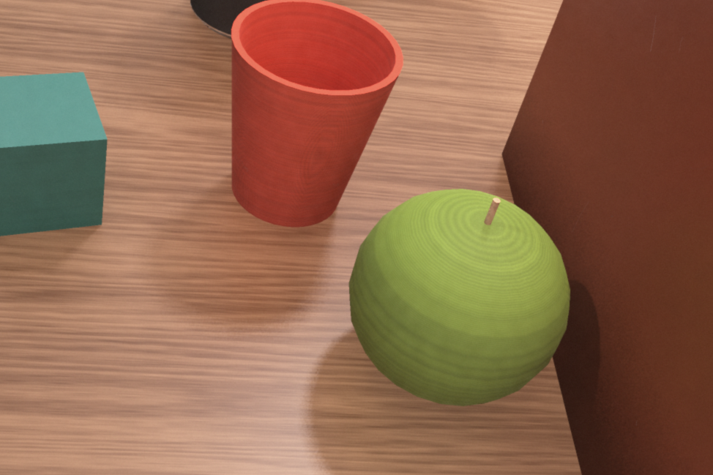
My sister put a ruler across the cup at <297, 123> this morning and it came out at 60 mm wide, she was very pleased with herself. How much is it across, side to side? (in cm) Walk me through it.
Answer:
Actual size = 6.0 cm (as stated)
There's nothing to calculate: the width is 6.0 cm.
